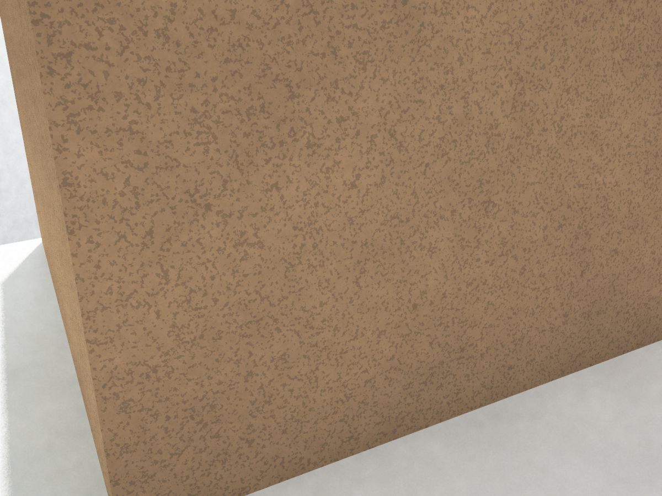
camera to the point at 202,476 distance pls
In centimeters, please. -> The camera is separated from the point at 202,476 by 21.3 centimeters.
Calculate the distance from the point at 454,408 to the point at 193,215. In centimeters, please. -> Between the point at 454,408 and the point at 193,215, the distance is 15.1 centimeters.
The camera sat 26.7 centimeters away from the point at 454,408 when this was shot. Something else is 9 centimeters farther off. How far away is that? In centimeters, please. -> That would be 35.7 centimeters.
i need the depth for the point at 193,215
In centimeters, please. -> The point at 193,215 has a depth from the camera of 18.6 centimeters.
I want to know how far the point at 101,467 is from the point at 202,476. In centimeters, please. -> Taking depth into account, the point at 101,467 and the point at 202,476 are 4.7 centimeters apart.
